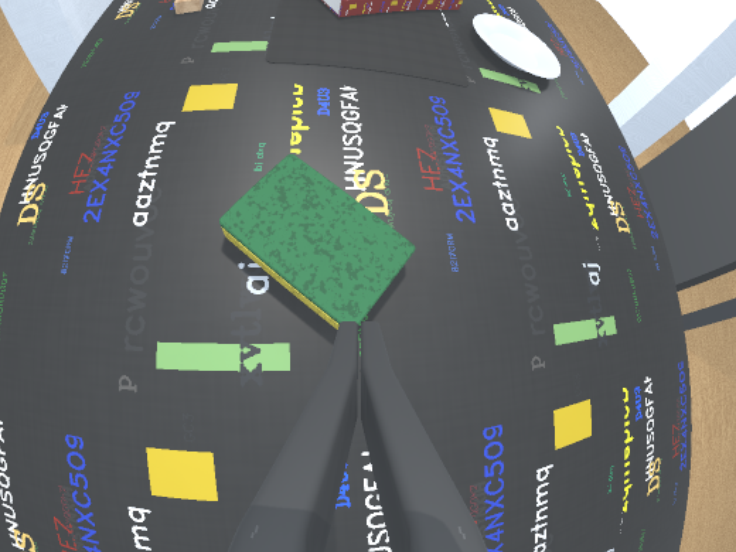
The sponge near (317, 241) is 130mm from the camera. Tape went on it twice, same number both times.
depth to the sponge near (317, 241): 130mm
